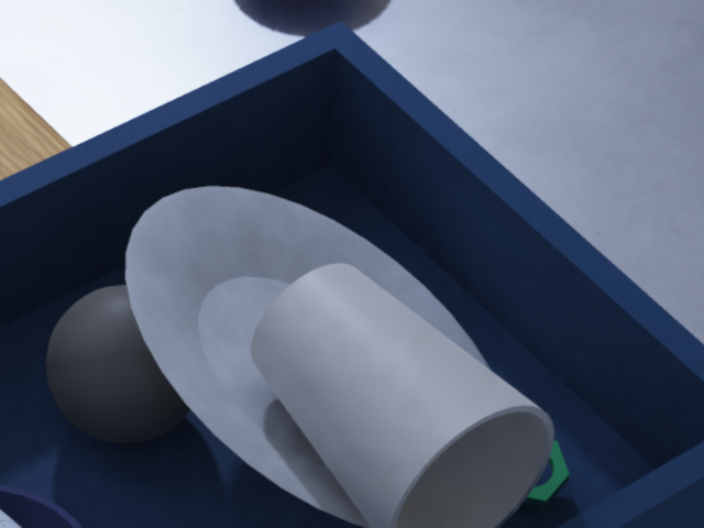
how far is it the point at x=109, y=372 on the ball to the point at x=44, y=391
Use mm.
74

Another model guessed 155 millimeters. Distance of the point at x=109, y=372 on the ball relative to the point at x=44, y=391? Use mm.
74

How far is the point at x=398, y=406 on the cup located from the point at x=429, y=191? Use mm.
208

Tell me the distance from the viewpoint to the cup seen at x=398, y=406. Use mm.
1116

